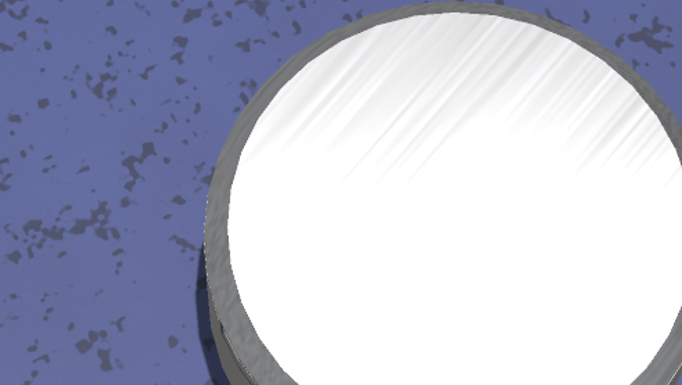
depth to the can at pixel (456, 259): 0.49 m
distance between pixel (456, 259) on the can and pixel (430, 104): 0.03 m
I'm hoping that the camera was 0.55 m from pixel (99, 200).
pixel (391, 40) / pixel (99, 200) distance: 0.06 m
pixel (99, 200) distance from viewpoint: 0.53 m
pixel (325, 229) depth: 0.49 m
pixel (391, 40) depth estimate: 0.51 m
